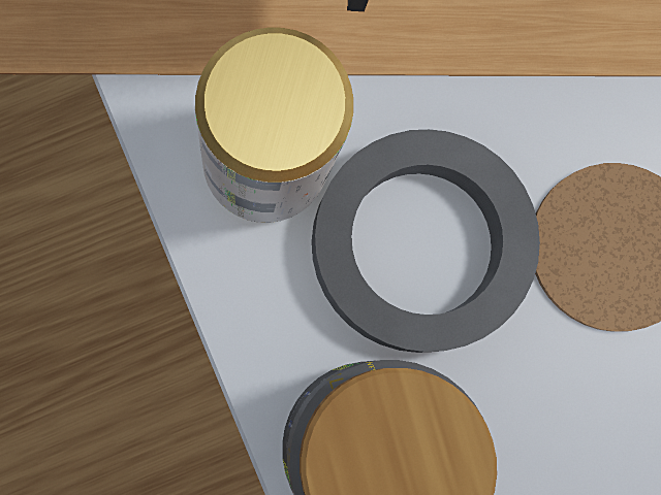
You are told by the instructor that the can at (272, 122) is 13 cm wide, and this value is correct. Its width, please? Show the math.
Physical size ~ 13.0 cm (given)
No estimate is needed, so the answer is 13.0 cm.
